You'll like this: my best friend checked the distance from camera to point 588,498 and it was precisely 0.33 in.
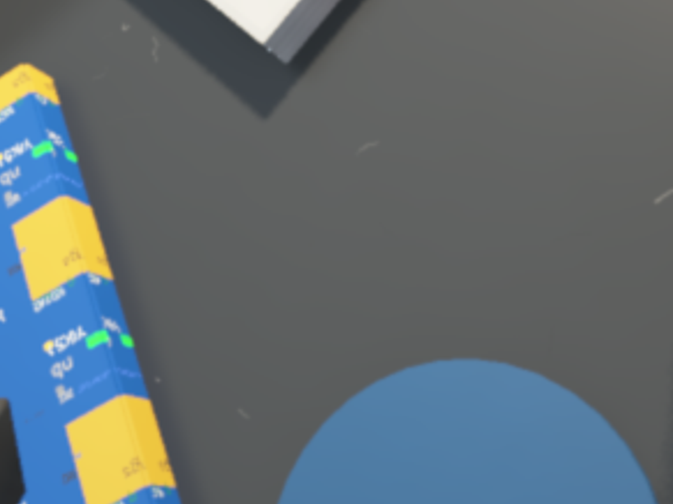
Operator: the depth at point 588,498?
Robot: 0.33 in can't be right. It looks like about 8.5 in.
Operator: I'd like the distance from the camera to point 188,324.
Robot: 10.8 in.
